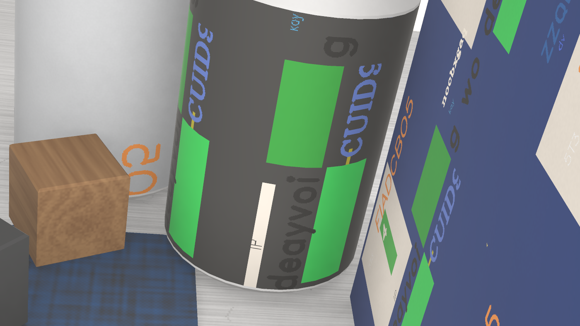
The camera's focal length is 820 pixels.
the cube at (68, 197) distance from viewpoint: 27.2 centimetres.
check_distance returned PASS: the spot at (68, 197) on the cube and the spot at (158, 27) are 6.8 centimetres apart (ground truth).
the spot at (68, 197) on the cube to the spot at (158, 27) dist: 6.8 centimetres.
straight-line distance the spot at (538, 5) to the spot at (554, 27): 1 centimetre.
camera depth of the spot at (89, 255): 28.9 centimetres.
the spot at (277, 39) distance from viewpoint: 23.9 centimetres.
